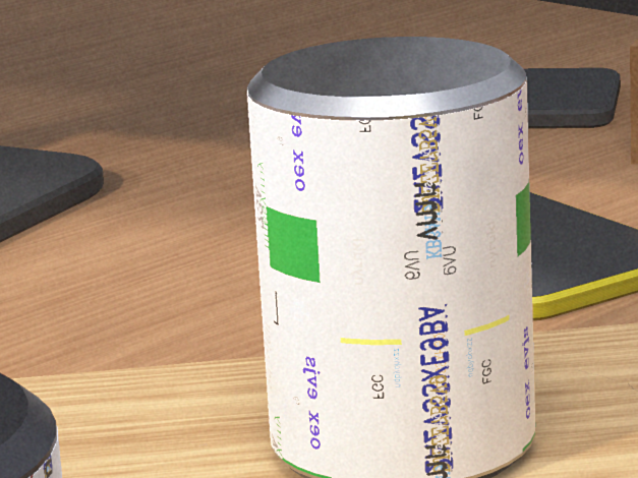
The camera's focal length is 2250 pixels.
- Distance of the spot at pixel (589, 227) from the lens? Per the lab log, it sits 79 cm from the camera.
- The distance from the camera to the spot at pixel (589, 227) is 79 cm.
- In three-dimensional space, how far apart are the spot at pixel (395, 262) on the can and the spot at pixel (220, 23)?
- The 3D distance between the spot at pixel (395, 262) on the can and the spot at pixel (220, 23) comes to 61.2 cm.
